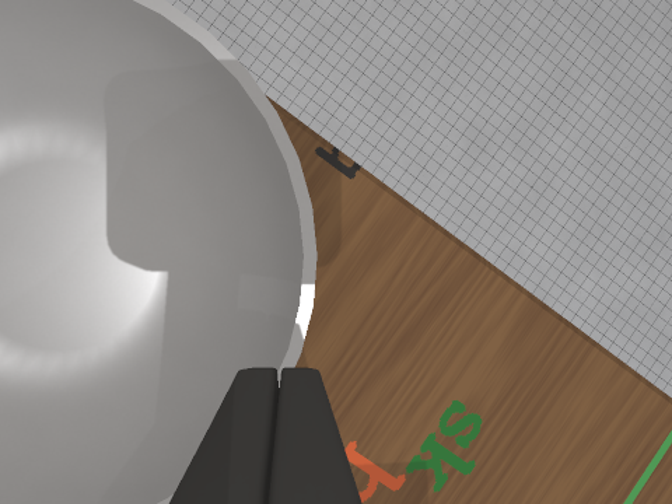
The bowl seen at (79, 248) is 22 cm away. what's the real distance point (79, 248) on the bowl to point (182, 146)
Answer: 5 cm
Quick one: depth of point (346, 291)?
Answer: 23.8 cm
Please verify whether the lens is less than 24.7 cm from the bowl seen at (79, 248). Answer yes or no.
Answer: yes
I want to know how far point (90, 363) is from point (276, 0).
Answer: 102.1 cm
